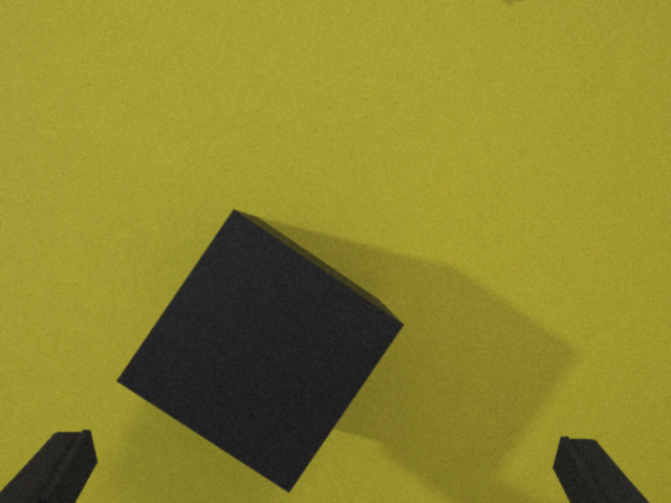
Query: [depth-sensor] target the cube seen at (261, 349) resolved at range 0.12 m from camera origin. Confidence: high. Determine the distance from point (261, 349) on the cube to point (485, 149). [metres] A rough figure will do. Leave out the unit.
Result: 0.1
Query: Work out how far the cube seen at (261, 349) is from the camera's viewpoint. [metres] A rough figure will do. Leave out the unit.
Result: 0.12
